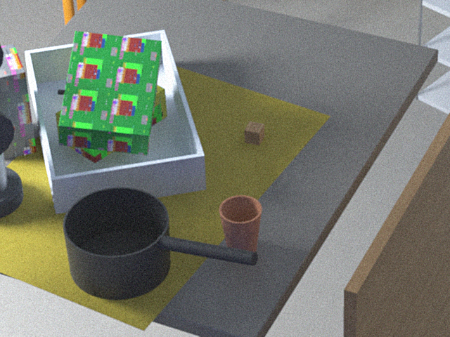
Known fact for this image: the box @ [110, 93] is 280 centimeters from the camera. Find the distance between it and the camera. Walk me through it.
Distance = 280.0 cm, as given
There's nothing to calculate: the depth is 280.0 cm.
